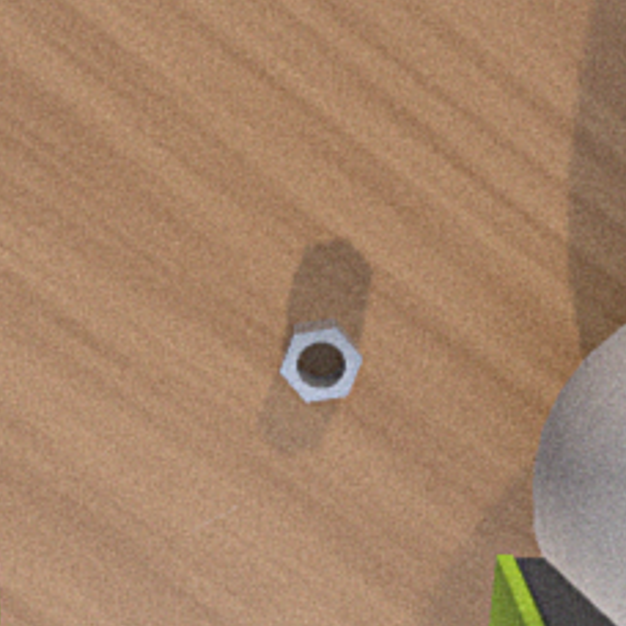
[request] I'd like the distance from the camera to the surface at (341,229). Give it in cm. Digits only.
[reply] 18.8
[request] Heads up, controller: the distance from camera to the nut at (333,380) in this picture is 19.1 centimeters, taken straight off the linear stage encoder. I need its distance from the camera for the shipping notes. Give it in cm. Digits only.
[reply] 19.1
